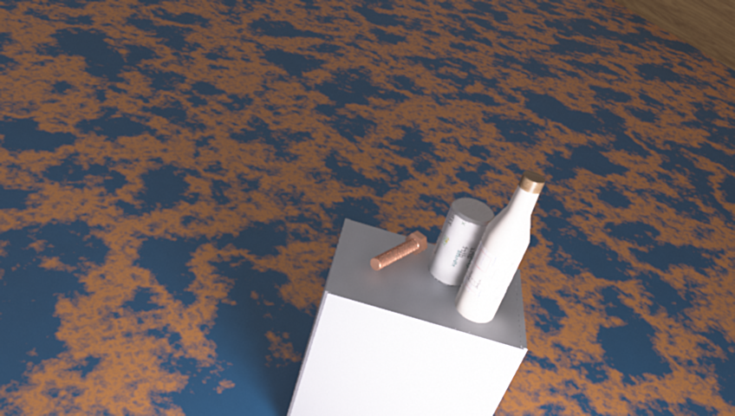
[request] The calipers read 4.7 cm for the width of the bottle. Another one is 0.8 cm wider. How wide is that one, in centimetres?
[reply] 5.5
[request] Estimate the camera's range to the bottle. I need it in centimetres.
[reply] 79.7
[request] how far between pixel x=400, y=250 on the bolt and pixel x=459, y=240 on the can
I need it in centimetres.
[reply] 7.9
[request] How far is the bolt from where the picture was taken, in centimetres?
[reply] 89.4
